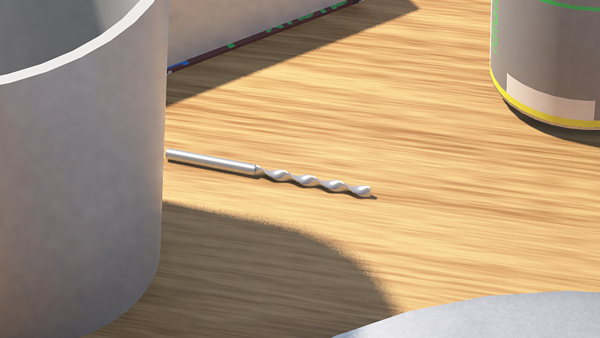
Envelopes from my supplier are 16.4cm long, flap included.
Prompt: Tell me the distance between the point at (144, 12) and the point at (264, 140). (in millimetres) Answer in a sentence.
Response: In the real scene, the point at (144, 12) and the point at (264, 140) are separated by 106 millimetres, point to point.

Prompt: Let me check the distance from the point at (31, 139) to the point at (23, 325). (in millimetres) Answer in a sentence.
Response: The distance from the point at (31, 139) to the point at (23, 325) is 61 millimetres.

